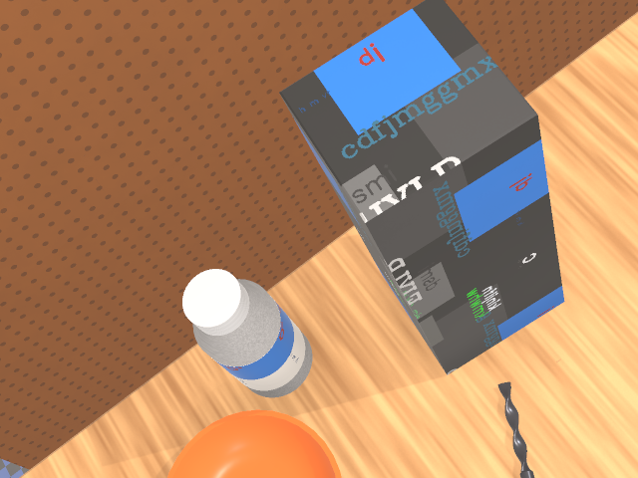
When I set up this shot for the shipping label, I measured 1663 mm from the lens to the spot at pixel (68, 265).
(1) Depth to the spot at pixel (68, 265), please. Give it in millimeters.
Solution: 1663
